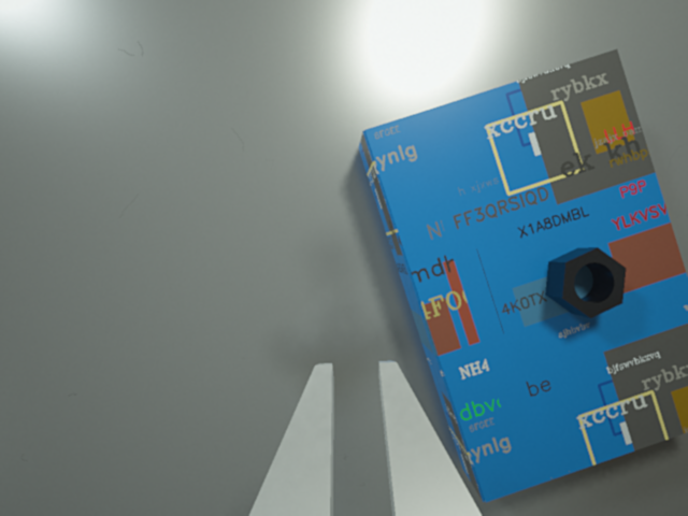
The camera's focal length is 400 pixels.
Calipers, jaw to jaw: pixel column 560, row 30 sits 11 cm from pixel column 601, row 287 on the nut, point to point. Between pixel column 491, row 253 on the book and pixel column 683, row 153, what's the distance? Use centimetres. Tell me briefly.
10.4 centimeters
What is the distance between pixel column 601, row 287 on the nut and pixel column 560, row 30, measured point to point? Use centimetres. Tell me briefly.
Straight line: 11 centimeters.
